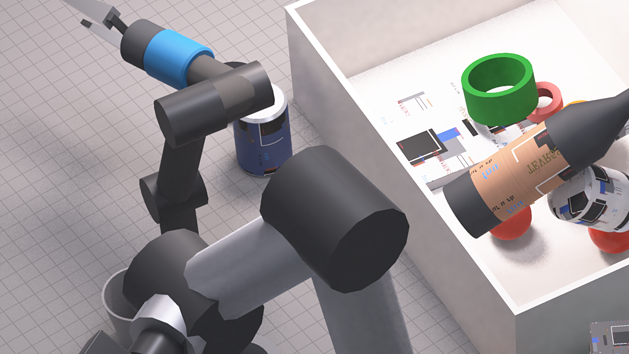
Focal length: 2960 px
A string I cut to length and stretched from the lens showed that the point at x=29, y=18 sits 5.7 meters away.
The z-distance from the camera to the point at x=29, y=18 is 5.7 meters.
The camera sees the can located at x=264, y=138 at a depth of 5.3 meters.
